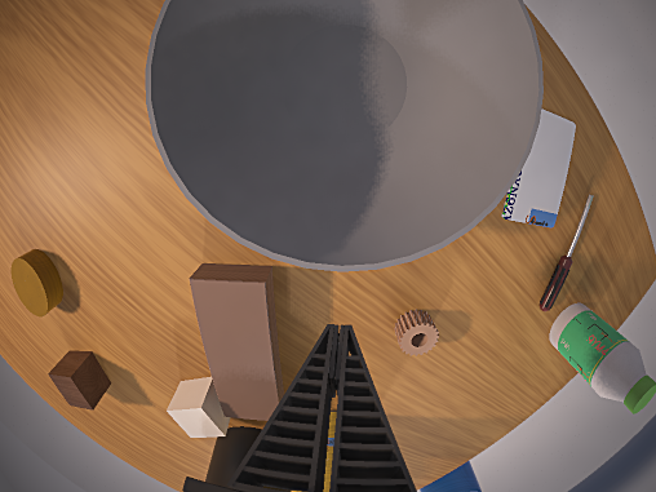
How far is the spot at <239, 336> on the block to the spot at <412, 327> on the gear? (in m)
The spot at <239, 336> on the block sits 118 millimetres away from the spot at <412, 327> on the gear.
0.118 meters

